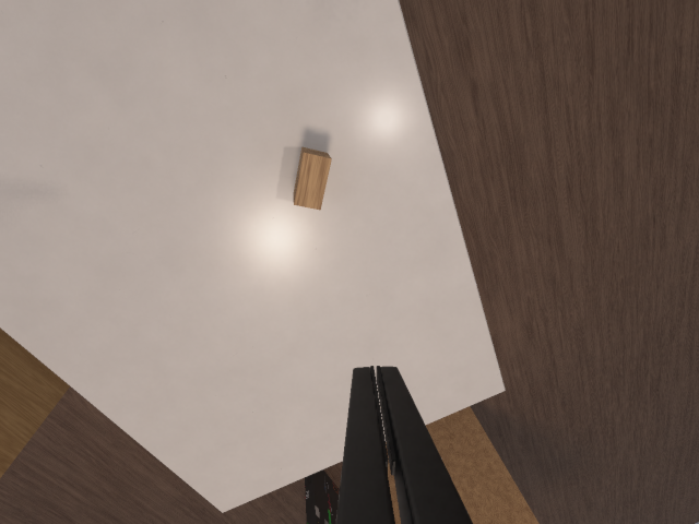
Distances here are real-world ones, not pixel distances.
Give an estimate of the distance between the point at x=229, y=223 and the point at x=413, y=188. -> ~0.231 meters
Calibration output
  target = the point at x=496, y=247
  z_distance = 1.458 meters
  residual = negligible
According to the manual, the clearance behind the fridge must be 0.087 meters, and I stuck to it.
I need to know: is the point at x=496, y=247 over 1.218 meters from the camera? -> yes
